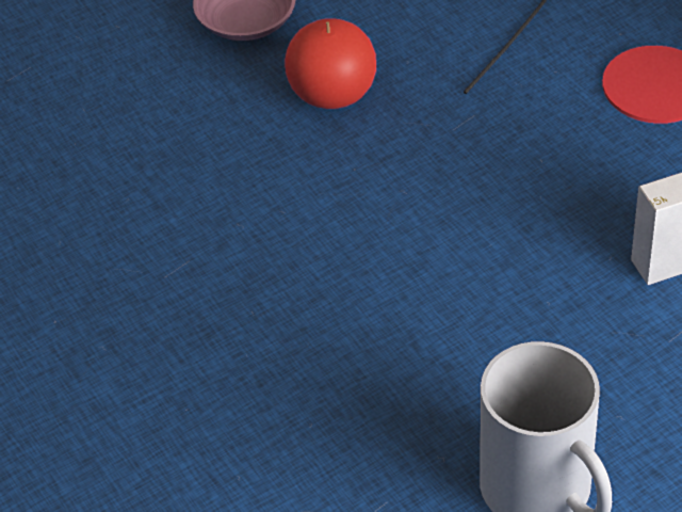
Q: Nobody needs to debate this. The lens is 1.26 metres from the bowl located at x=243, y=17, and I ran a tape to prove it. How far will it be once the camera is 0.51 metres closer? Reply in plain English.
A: That comes to 0.75 metres.
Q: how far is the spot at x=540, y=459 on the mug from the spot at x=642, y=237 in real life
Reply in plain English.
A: Measured in 3D, the distance from the spot at x=540, y=459 on the mug to the spot at x=642, y=237 is 0.19 metres.
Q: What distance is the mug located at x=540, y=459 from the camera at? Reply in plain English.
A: The distance from the camera to the mug located at x=540, y=459 is 0.93 metres.
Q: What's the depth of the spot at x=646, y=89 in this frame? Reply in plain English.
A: The spot at x=646, y=89 sits 1.19 metres from the camera.
